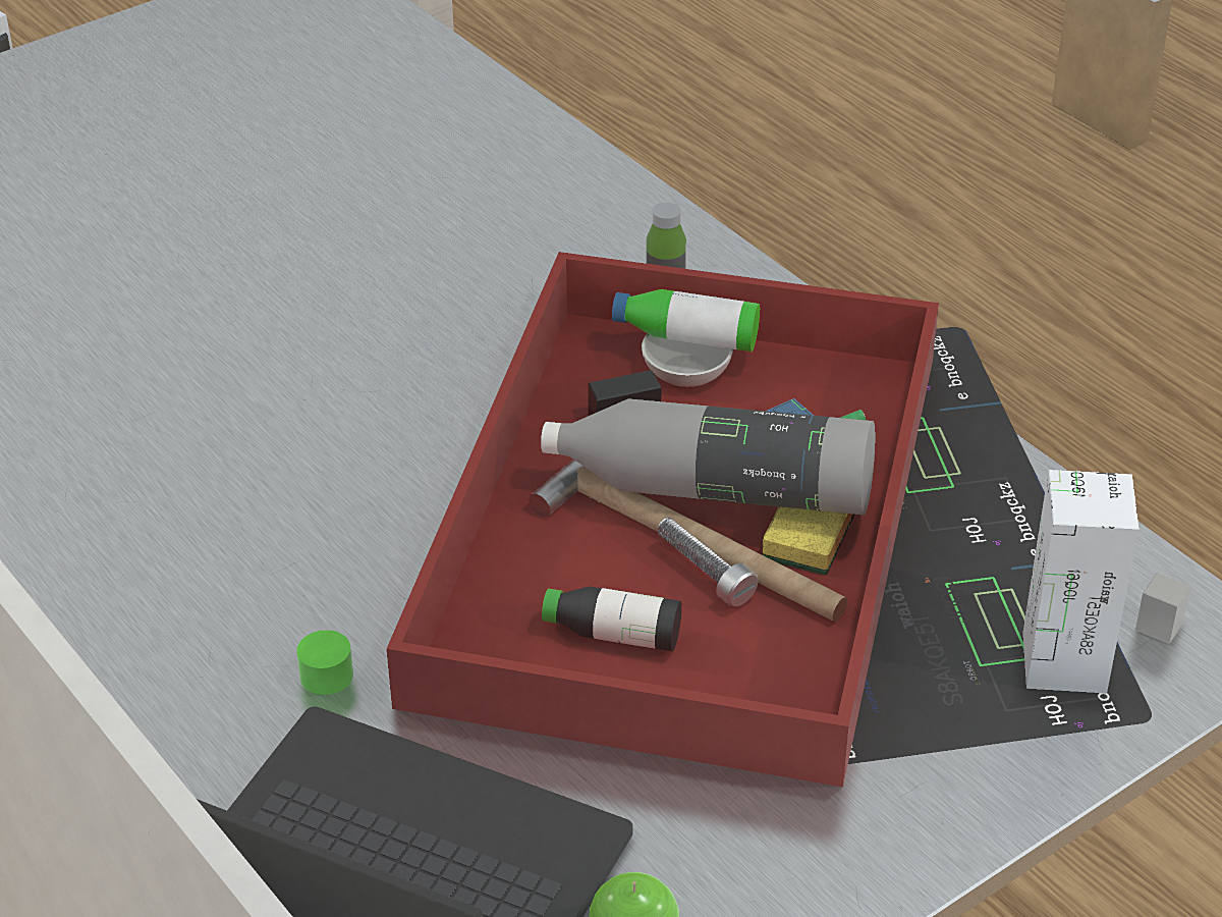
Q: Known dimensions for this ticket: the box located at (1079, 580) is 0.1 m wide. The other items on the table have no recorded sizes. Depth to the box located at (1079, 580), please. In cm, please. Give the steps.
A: Real size = 10.0 cm (your figure)
Edges: (1033, 574), (1126, 588)
Size in the image = √((1126 - 1033)² + (588 - 574)²) = 94 px
Focal length ≈ 2300 px
Distance = focal length × real size / size in the image = 2300 × 10.0 / 94 = 244.7 cm
